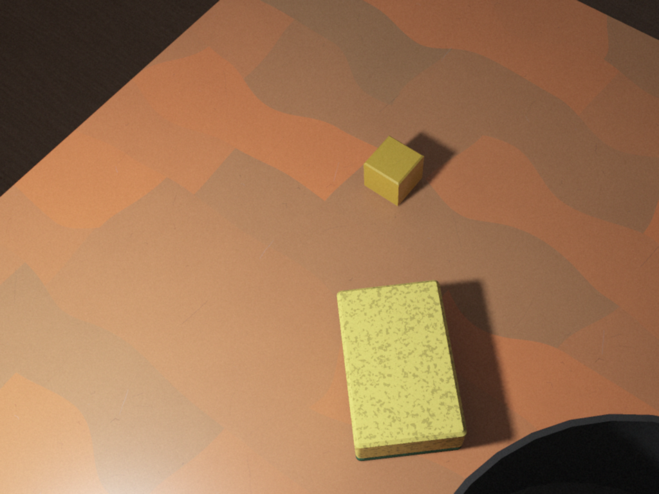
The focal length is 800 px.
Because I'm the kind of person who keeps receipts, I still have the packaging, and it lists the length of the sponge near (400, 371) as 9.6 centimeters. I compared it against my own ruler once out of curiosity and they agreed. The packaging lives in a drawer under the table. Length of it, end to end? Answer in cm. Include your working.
True size ≈ 9.6 cm, as given
No estimate is needed, so the answer is 9.6 cm.
